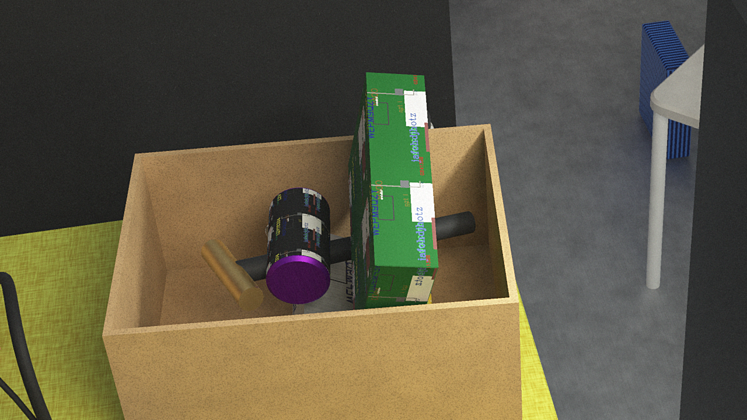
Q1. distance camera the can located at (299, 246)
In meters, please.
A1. I'd say 1.46m.

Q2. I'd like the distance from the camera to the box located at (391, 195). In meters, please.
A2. Looks like 1.37m.

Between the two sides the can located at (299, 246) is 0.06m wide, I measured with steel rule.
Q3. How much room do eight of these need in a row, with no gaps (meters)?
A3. That comes to 0.48m.

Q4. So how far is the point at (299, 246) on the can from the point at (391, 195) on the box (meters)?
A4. I get 0.13m.

